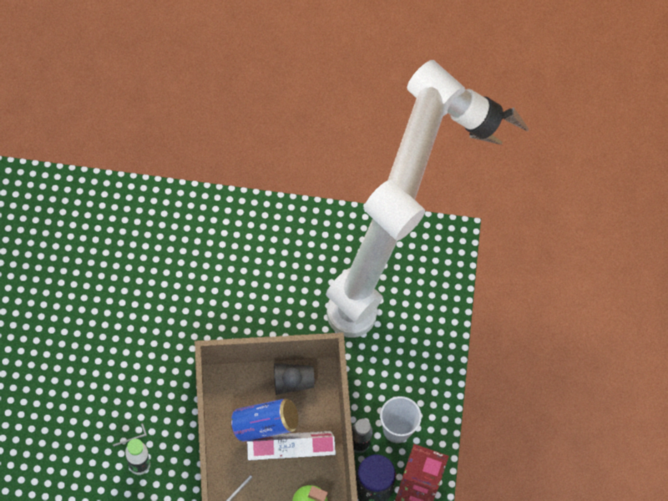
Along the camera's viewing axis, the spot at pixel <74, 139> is 4.37 metres out.
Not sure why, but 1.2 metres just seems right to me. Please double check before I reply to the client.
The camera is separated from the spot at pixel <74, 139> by 4.37 metres.
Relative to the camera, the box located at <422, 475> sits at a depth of 3.15 metres.
